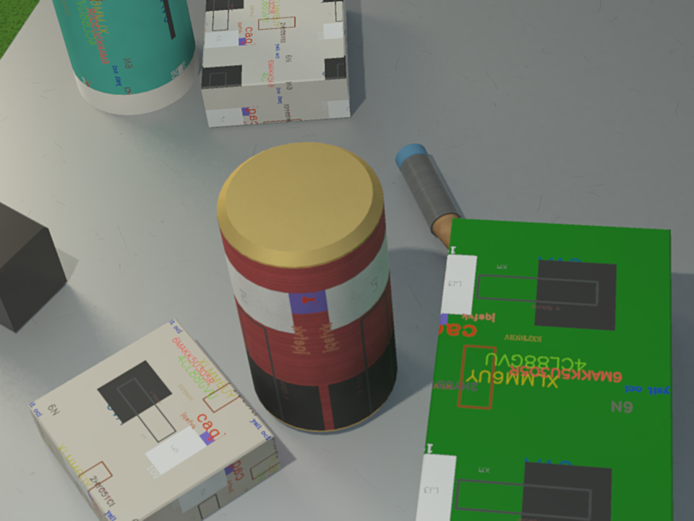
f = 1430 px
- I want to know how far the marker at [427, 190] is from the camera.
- approximately 69.9cm
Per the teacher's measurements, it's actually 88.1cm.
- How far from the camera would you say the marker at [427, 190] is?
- 88.1cm
